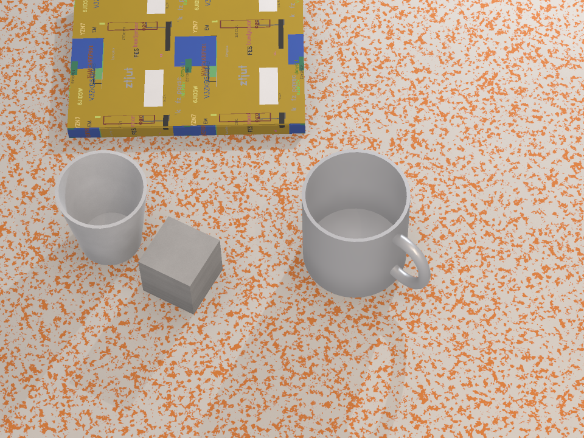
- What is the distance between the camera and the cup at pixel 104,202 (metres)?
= 1.6
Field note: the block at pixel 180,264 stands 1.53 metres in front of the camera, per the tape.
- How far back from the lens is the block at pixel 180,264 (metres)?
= 1.53
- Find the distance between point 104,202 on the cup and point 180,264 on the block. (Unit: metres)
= 0.11
